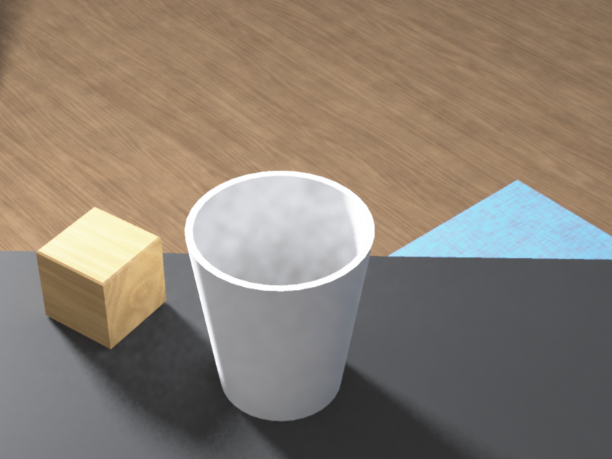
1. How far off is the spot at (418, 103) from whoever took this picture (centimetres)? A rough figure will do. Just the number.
287
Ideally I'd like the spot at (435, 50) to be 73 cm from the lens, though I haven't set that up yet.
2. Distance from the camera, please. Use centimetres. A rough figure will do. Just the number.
303
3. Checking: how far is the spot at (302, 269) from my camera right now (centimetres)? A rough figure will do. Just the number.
60
